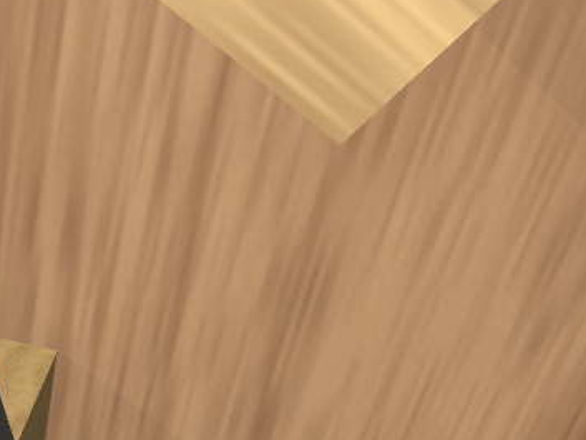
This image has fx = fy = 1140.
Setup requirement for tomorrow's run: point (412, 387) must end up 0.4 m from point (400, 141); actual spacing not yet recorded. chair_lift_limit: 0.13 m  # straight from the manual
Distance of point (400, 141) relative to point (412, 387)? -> about 0.033 m
